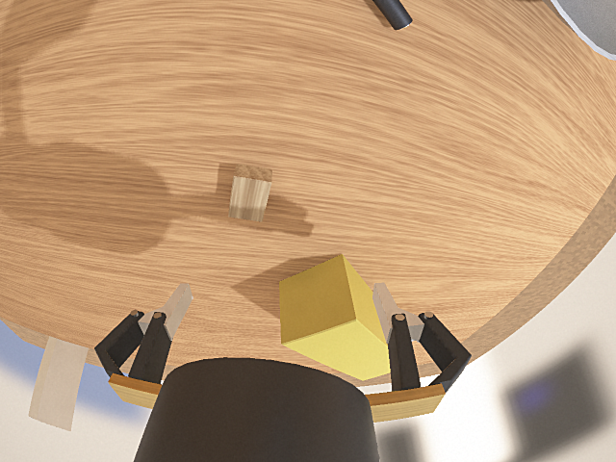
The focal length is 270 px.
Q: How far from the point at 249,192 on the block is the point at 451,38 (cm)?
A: 13.8
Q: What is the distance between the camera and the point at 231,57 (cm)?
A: 10.7
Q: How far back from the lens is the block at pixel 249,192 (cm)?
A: 14.5
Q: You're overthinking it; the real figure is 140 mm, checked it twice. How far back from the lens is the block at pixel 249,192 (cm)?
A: 14
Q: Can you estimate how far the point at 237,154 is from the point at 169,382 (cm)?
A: 11.3
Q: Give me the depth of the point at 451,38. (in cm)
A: 9.9
